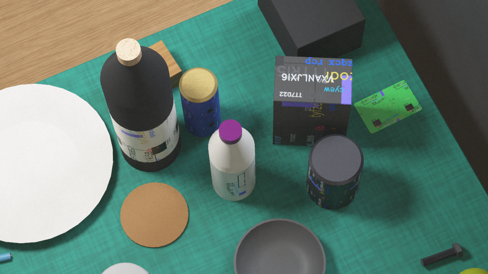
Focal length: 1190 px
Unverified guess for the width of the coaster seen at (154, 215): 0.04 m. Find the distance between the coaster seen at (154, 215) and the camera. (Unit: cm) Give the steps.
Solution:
True size ≈ 9.6 cm
Opposite edges: (121, 223), (187, 206)
Size in the image = √((187 - 121)² + (223 - 206)²) = 68 px
Distance from the camera = focal length · true size / size in the image = 1190 · 9.6 / 68 = 168.0 cm
